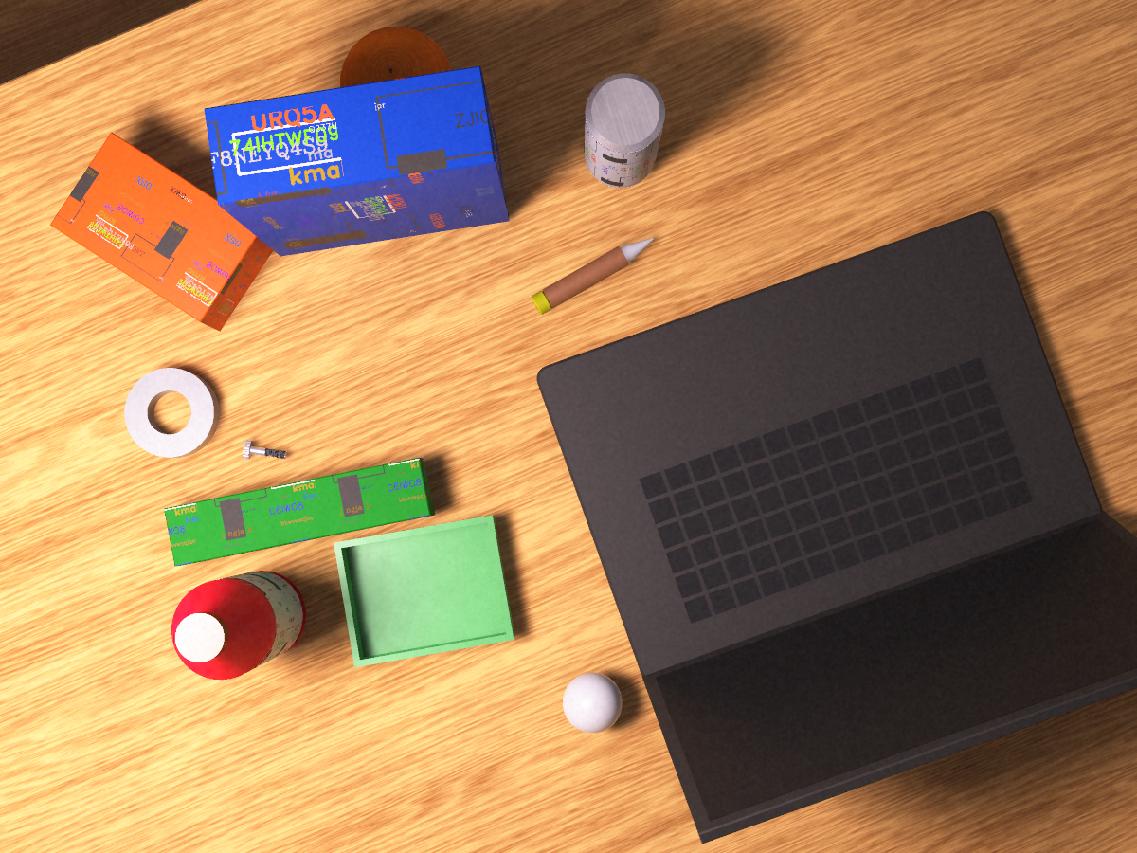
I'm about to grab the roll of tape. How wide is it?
Approximately 6.8 cm.
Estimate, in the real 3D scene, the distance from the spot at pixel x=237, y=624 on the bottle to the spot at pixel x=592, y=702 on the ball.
approx 26.7 cm
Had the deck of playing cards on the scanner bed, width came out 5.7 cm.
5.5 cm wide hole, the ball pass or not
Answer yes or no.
yes
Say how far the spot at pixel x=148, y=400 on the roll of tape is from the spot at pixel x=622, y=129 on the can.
Roughly 39.9 cm in a straight line.
